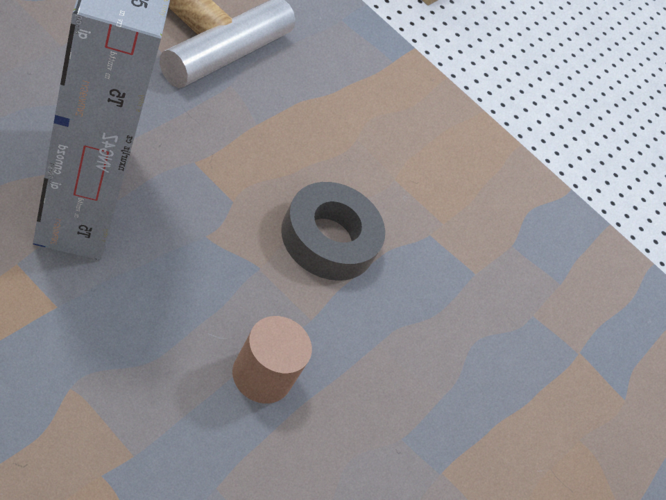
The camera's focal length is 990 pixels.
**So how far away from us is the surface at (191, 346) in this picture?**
It's 56 cm away.

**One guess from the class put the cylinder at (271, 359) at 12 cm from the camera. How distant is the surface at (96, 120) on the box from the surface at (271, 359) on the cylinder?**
It's about 15.5 cm.

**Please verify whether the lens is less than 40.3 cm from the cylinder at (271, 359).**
No

